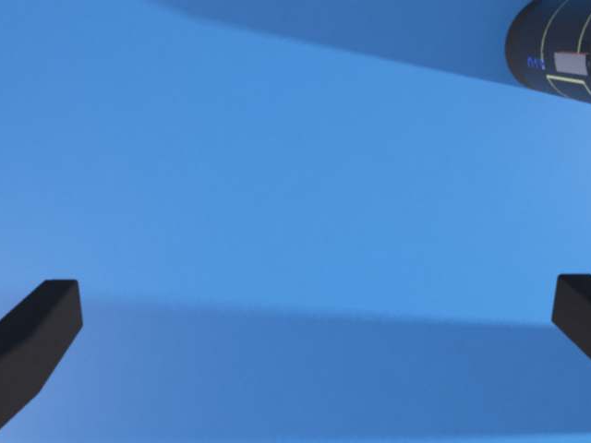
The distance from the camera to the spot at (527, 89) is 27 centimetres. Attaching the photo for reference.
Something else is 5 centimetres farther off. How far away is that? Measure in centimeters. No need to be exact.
32
